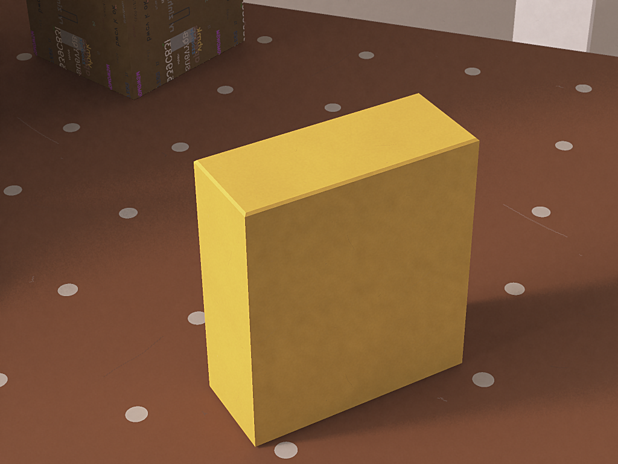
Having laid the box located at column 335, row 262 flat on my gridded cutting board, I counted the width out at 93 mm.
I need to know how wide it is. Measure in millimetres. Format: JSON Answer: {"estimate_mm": 93}
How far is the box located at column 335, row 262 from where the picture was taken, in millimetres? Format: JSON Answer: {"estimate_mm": 412}
